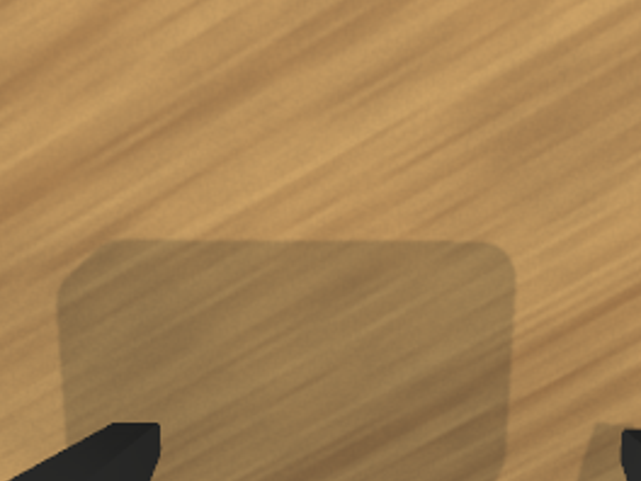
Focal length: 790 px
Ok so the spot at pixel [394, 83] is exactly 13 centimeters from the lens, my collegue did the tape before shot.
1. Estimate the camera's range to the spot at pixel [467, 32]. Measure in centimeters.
13 centimeters
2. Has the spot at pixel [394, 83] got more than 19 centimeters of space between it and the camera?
no
